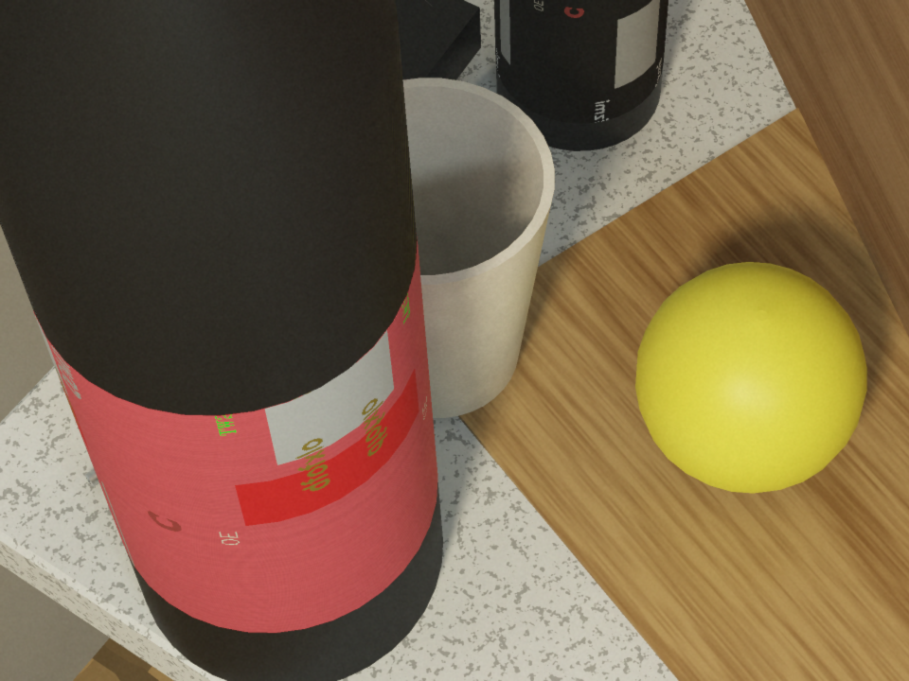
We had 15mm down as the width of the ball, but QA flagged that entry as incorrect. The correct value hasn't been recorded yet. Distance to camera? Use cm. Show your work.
Real size ≈ 6.5 cm
Endpoints: (640, 347), (862, 407)
Apparent size = √((862 - 640)² + (407 - 347)²) = 230 px
Focal length ≈ 2050 px
Distance = focal length × real size / apparent size = 2050 × 6.5 / 230 = 57.9 cm
